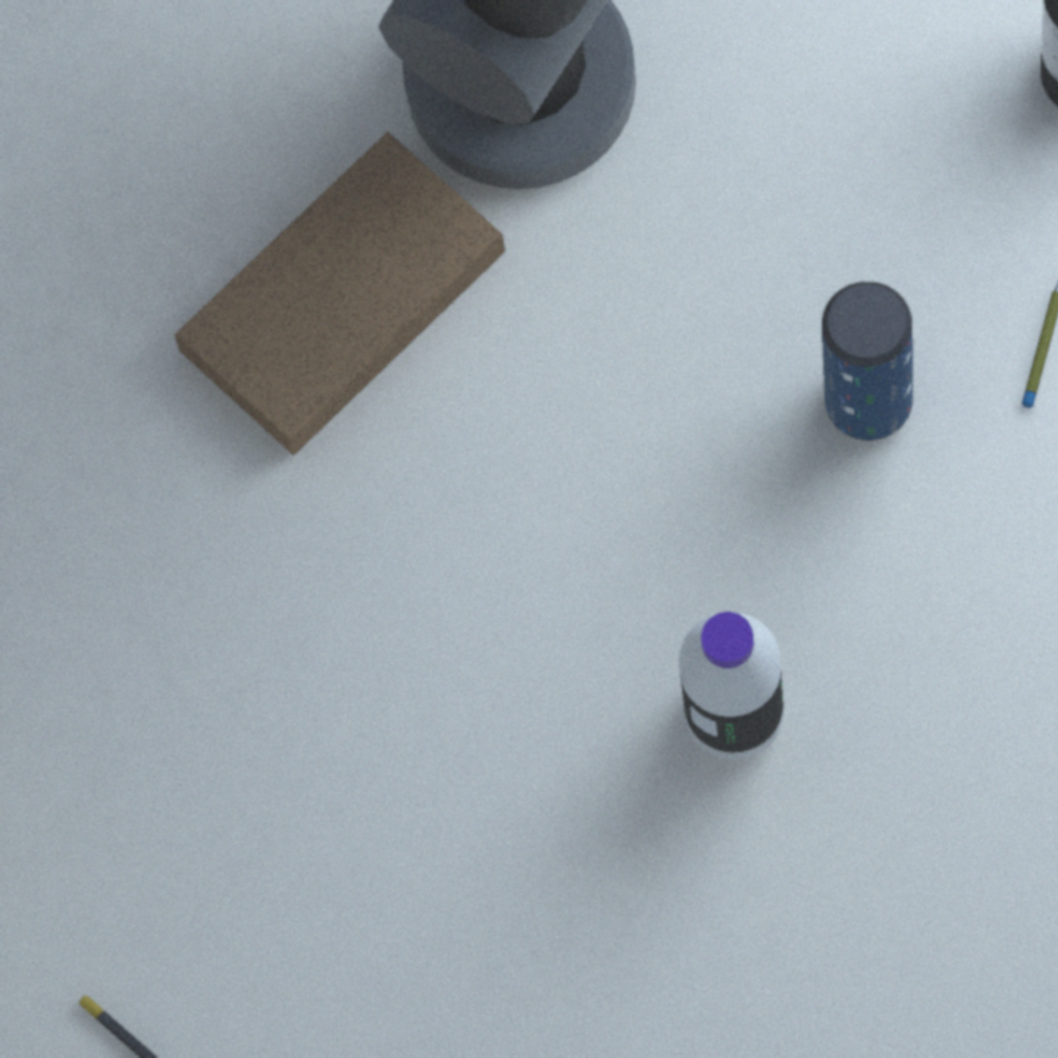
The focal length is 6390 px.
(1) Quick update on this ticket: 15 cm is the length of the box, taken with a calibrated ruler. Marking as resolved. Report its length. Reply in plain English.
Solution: The answer is 15 cm.
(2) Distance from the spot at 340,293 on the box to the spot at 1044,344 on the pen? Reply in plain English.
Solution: 34 cm
